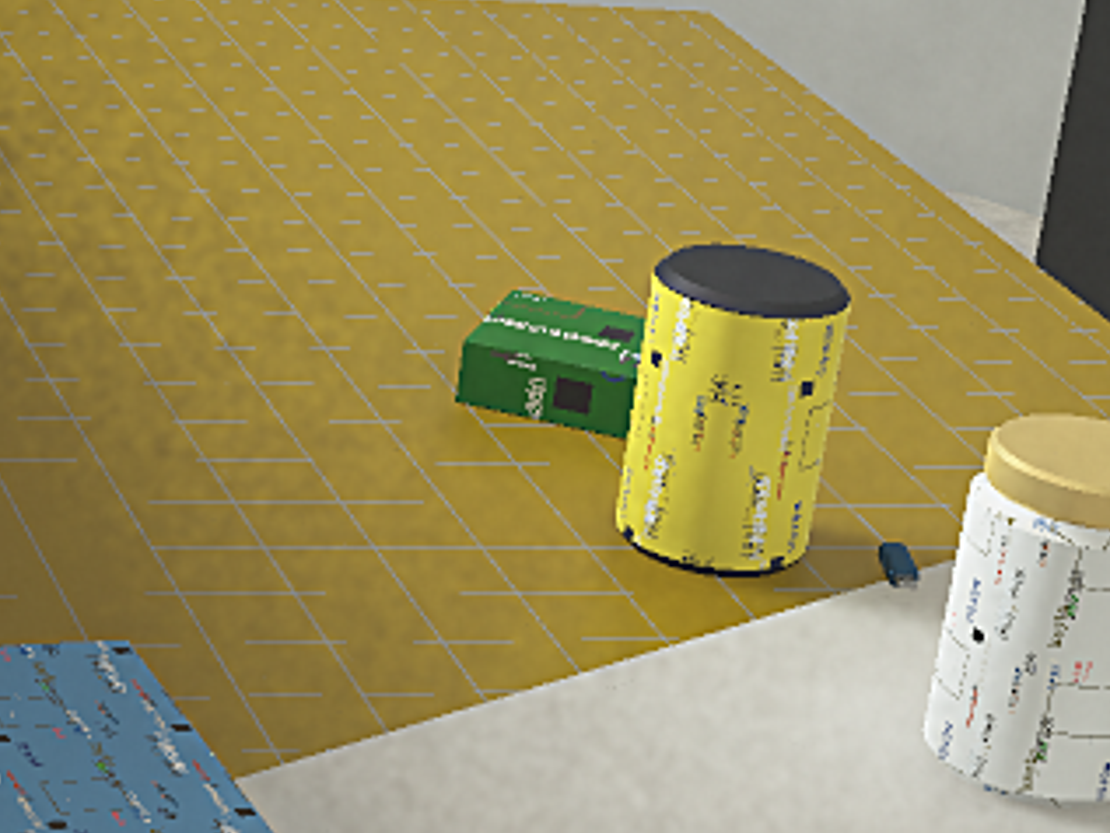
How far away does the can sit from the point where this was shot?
4.7 feet
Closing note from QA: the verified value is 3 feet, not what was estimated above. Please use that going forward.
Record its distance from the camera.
3 feet
